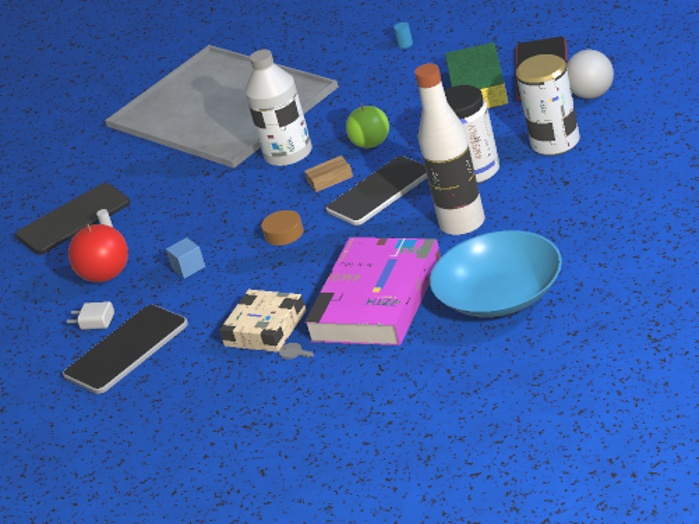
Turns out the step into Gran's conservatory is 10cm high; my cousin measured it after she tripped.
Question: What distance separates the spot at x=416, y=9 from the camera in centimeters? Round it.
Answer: 333cm

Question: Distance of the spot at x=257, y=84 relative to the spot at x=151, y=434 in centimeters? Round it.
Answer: 59cm

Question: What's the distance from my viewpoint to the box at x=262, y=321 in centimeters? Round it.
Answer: 272cm

